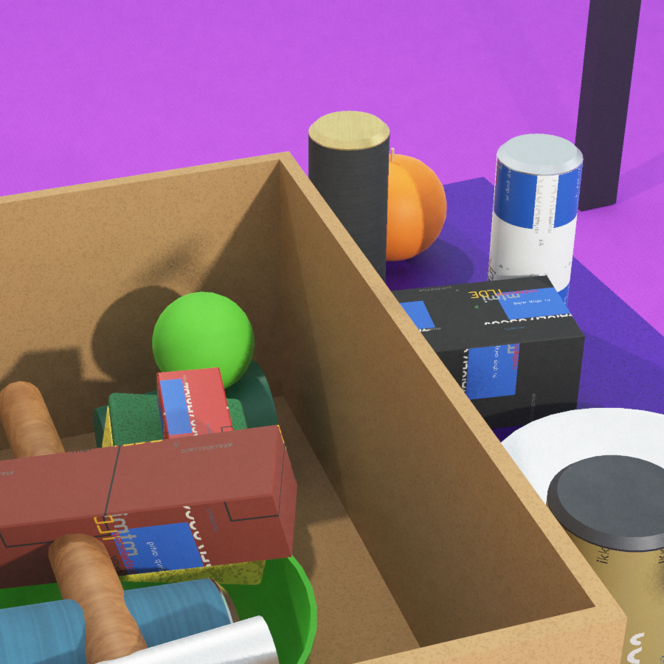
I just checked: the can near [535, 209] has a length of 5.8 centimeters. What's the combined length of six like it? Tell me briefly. It works out to 34.8 centimeters.
